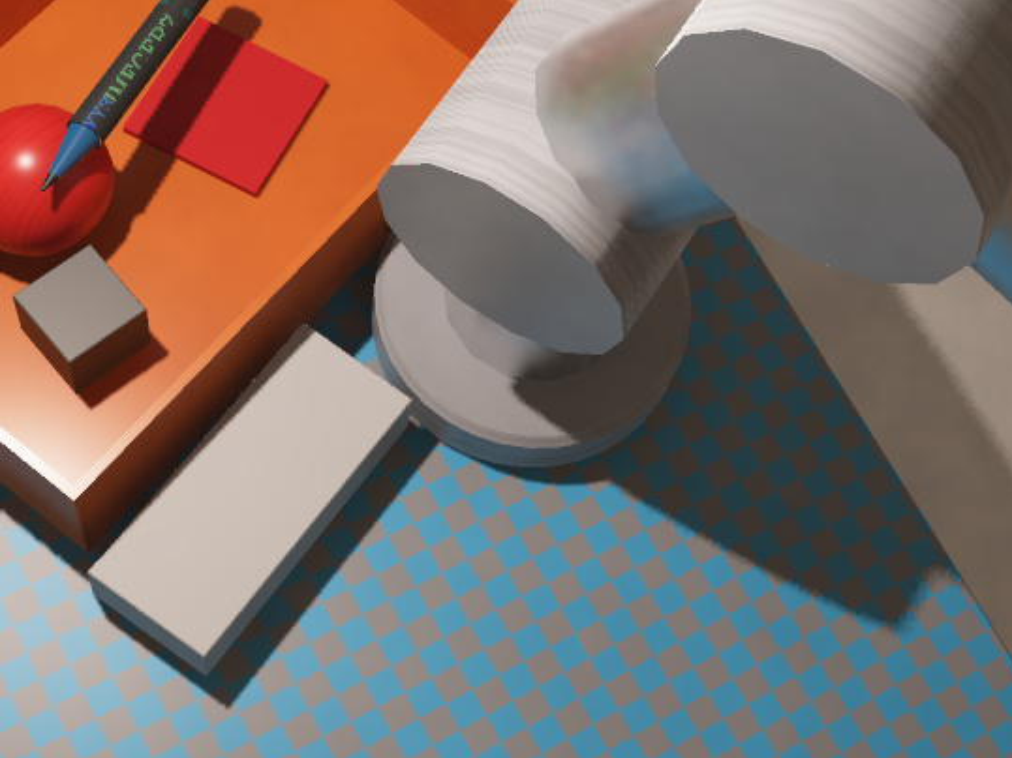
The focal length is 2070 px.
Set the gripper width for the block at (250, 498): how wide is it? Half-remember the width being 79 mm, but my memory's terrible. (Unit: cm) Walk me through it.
Distance from the camera ~ 87.0 cm
Edge pixels: (193, 449), (311, 543)
Span in the image = sqrt((311 - 193)**2 + (543 - 449)**2) = 151 px
Physical span = distance from the camera * span in the image / focal length = 87.0 * 151 / 2070 = 6.3 cm
